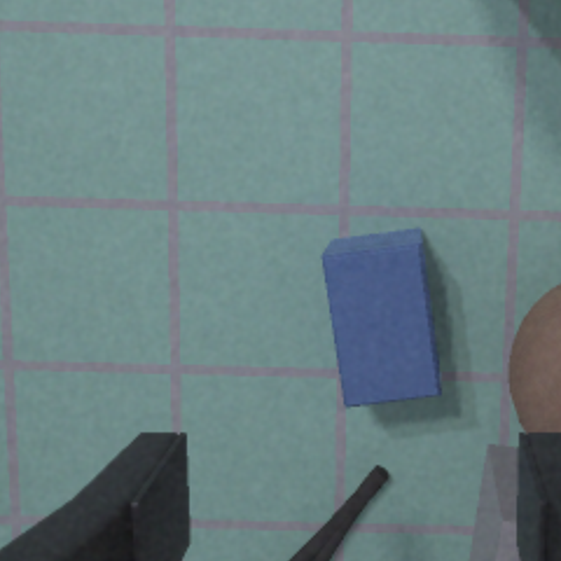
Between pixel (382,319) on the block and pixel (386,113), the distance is 66 millimetres.
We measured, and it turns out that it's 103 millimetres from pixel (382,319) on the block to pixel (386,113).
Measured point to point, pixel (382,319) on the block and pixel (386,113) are 103 millimetres apart.
